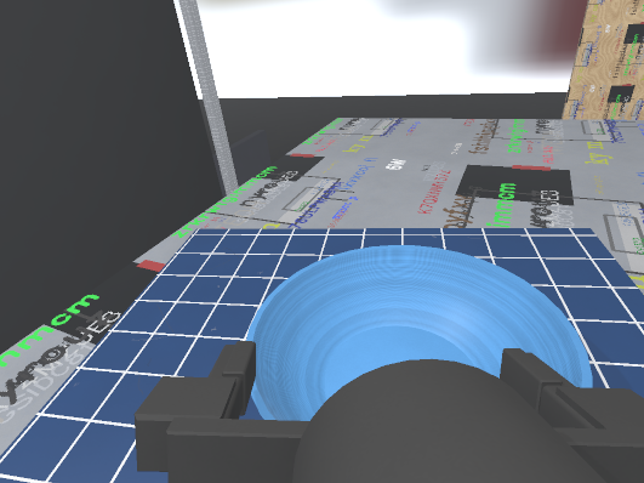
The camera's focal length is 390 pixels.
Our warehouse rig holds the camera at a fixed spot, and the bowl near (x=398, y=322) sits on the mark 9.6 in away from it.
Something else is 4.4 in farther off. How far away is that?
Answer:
Going by the figure you gave, it's 14 in.
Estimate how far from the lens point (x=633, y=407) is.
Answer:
4.7 in.
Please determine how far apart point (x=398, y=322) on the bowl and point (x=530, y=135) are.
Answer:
It comes to 16.4 in.
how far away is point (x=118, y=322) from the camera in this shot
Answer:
The depth is 10.9 in.
